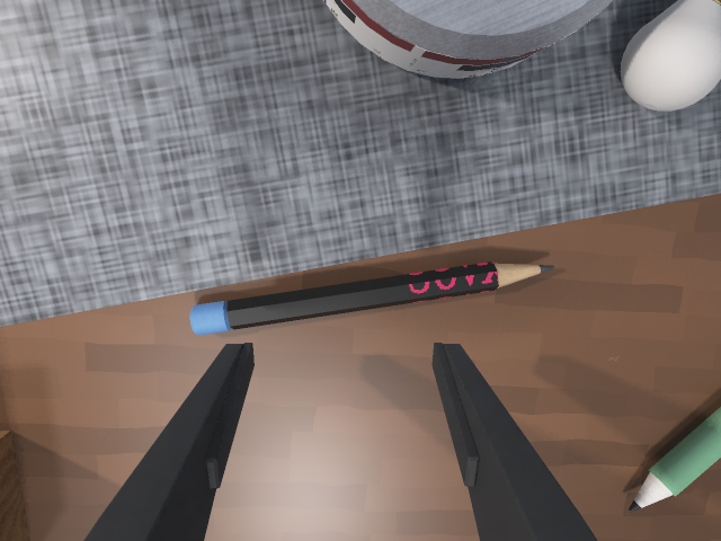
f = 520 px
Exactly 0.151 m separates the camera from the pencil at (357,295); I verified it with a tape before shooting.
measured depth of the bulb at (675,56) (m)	0.13
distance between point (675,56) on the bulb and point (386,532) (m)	0.165
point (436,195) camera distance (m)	0.155
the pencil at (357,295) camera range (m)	0.151
